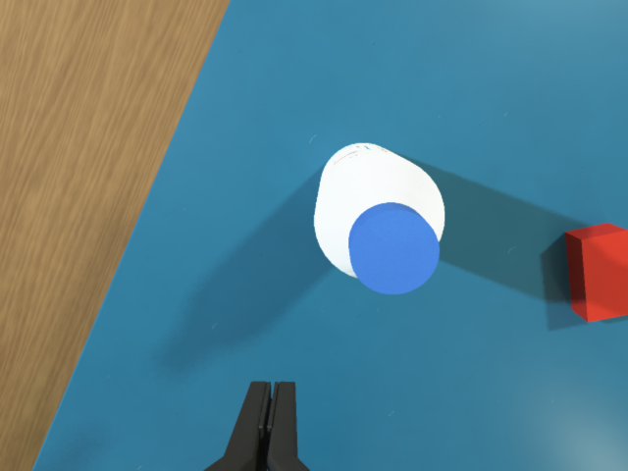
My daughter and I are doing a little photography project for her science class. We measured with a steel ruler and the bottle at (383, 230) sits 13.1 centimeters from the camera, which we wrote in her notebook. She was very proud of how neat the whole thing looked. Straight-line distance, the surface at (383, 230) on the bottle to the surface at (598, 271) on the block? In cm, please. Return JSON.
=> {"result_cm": 21.4}
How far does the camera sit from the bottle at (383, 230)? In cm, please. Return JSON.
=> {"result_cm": 13.1}
